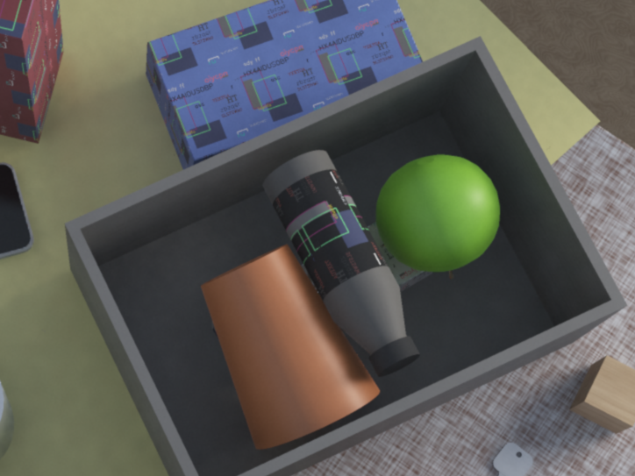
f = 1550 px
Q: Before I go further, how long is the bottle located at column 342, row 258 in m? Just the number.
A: 0.153
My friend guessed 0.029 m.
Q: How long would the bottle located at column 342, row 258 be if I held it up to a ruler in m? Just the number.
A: 0.153
